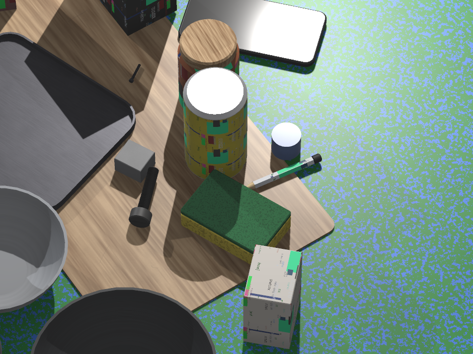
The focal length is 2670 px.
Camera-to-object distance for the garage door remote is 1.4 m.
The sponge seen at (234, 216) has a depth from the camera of 2.75 m.
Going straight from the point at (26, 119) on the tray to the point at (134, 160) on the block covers 0.14 m.
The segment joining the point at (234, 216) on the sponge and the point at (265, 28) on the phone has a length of 0.26 m.
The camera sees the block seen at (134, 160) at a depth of 2.8 m.
